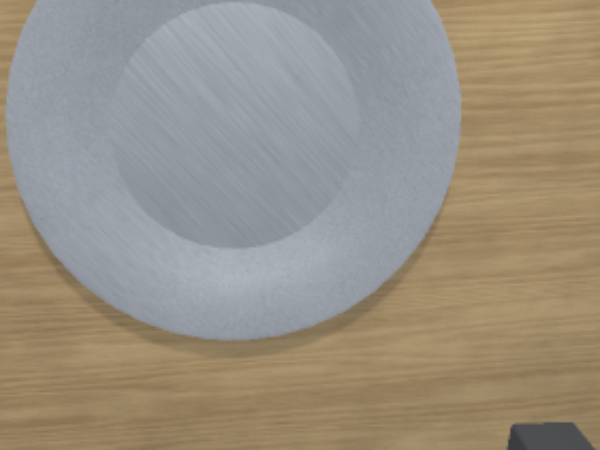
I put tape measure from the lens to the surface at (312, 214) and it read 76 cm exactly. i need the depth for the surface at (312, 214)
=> 76 cm
